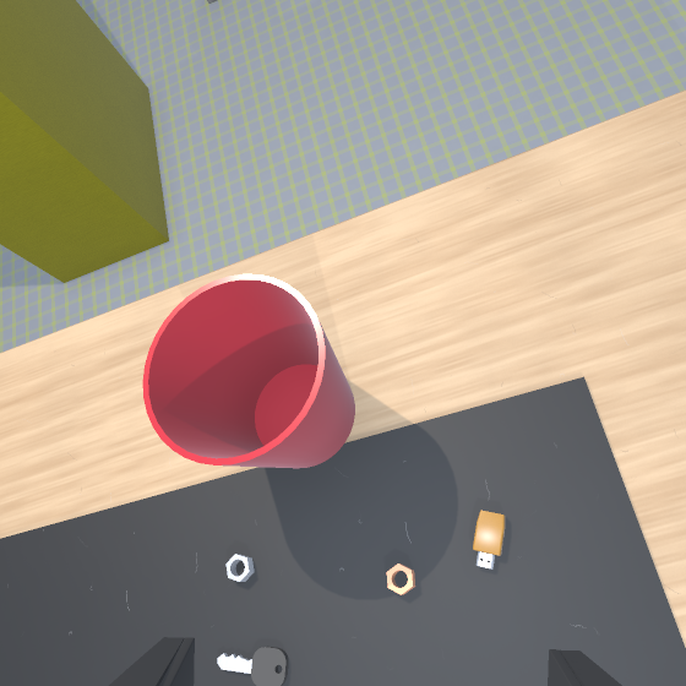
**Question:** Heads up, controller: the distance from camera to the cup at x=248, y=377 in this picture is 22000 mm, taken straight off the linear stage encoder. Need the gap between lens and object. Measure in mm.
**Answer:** I think there's been a mix-up: it looks like 366 mm, not 22000 mm.

